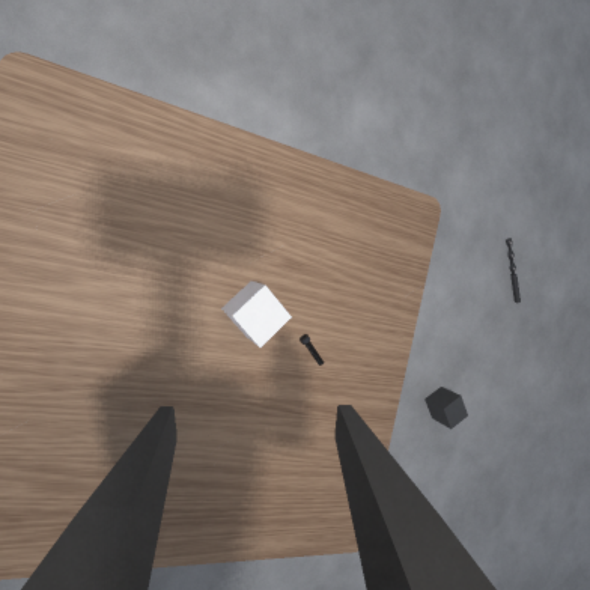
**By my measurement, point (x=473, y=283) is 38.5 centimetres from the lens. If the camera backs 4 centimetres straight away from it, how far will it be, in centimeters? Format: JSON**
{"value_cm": 42.5}

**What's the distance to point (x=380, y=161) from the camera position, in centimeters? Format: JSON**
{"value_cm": 32}

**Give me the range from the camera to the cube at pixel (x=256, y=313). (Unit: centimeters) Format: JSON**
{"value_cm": 25.4}

